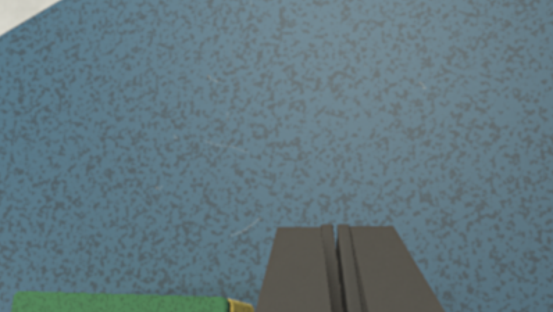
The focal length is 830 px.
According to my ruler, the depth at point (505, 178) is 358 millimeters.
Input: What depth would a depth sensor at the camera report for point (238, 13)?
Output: 416 millimeters
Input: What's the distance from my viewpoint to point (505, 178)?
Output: 358 millimeters
